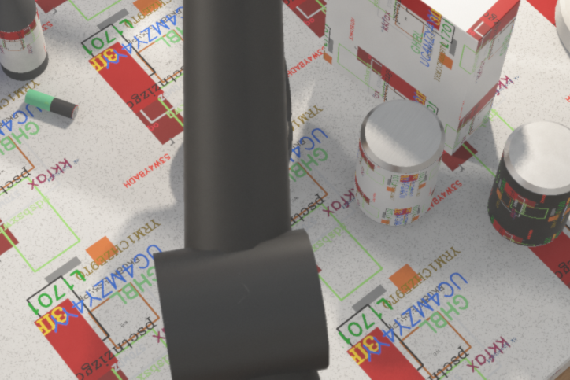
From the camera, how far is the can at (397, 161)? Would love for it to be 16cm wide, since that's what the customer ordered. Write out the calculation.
Real span ~ 7.1 cm
Opposite edges: (358, 154), (438, 170)
Apparent span = sqrt((438 - 358)**2 + (170 - 154)**2) = 82 px
Focal length ~ 1390 px
Depth = focal length * real span / apparent span = 1390 * 7.1 / 82 = 120.4 cm
